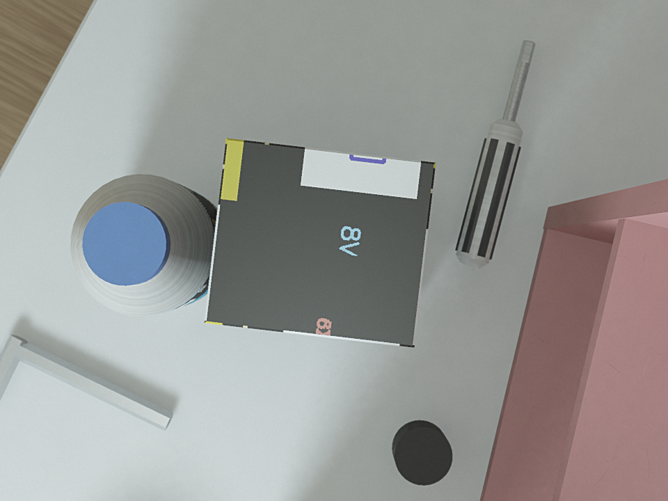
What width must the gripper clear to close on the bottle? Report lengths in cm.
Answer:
roughly 5.4 cm
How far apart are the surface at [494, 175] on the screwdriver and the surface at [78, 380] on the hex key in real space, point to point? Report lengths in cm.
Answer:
roughly 21.1 cm
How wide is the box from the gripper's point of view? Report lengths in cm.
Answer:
roughly 7.8 cm
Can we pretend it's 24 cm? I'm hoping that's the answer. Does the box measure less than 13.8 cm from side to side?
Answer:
yes
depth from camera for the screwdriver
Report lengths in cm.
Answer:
roughly 57.9 cm
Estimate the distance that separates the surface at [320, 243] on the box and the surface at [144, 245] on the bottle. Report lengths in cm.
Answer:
roughly 6.4 cm
